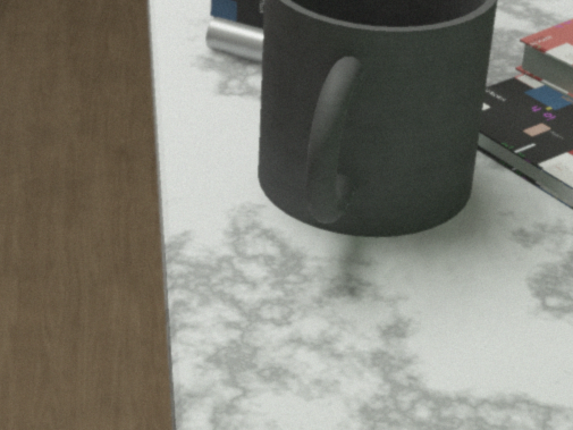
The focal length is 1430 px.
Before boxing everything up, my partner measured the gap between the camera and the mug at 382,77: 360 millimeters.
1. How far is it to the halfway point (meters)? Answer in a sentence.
Going by the figure you gave, it's 0.18 m.
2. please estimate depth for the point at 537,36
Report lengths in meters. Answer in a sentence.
The camera is 0.453 m from the point at 537,36.
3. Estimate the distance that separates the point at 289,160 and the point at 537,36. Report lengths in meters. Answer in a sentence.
I get 0.112 m.
